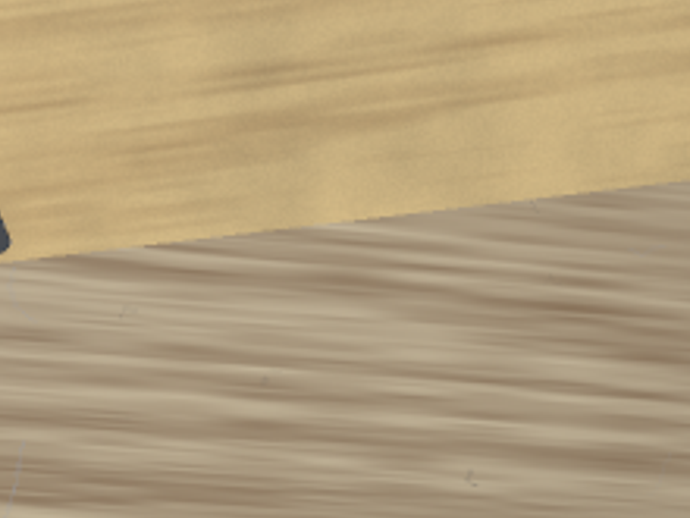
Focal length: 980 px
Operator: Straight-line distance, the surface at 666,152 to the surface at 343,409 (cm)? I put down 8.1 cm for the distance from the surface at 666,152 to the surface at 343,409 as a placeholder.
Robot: 9.8 cm
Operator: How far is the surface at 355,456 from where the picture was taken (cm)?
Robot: 25.1 cm
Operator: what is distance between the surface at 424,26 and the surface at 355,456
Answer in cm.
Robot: 10.7 cm
